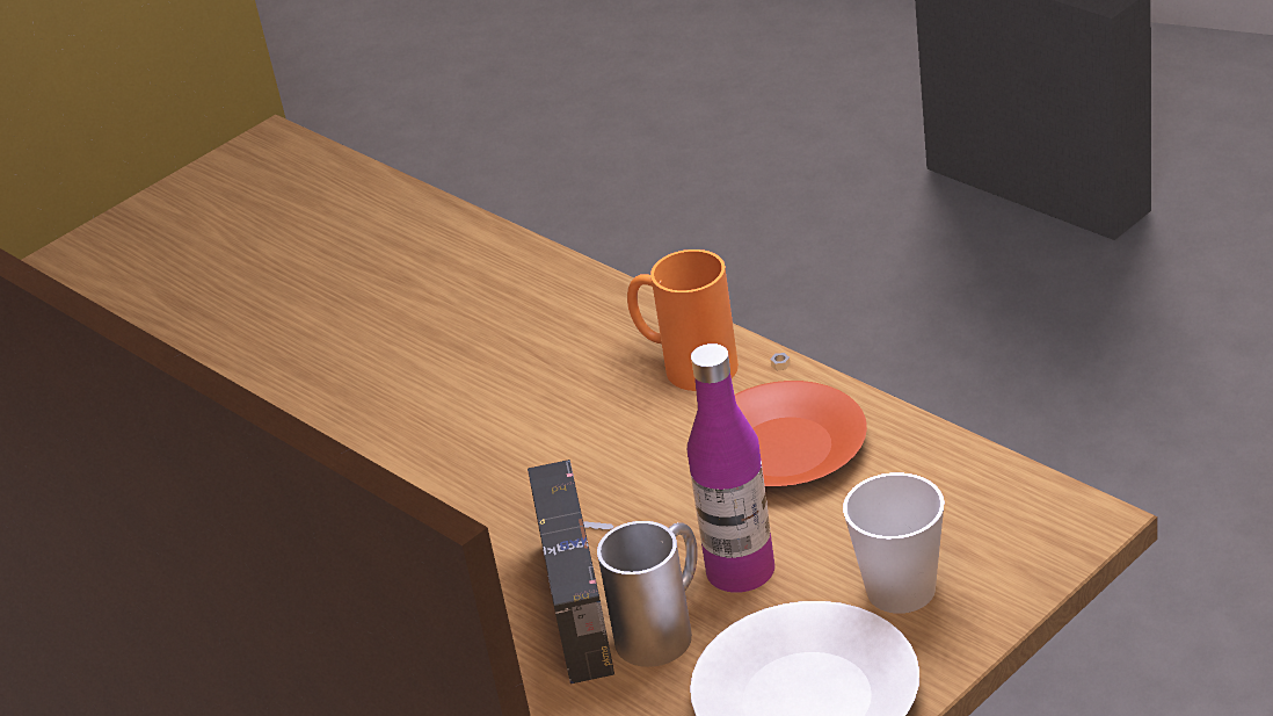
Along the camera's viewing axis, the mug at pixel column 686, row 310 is 2.2 m out.
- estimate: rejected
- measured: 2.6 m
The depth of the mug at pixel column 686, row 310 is 2.6 m.
